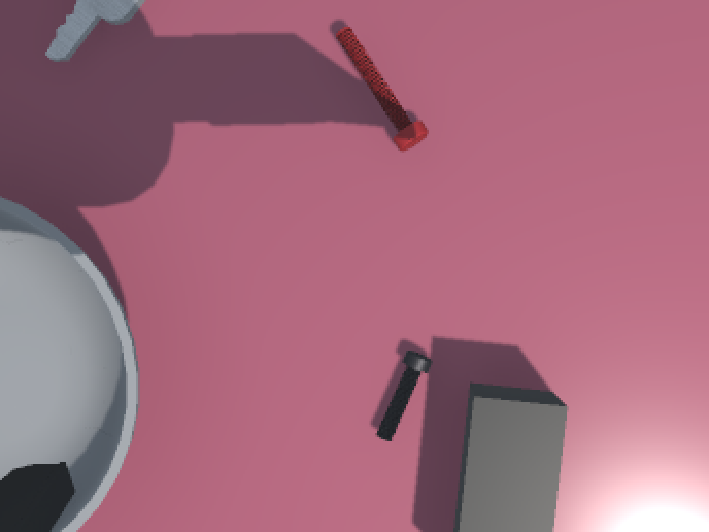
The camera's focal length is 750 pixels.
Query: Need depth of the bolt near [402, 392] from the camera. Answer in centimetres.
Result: 24.5 cm.
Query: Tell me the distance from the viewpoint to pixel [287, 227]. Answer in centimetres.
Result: 25.8 cm.
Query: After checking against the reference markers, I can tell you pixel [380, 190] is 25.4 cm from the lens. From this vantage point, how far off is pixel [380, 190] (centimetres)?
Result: 25.4 cm.
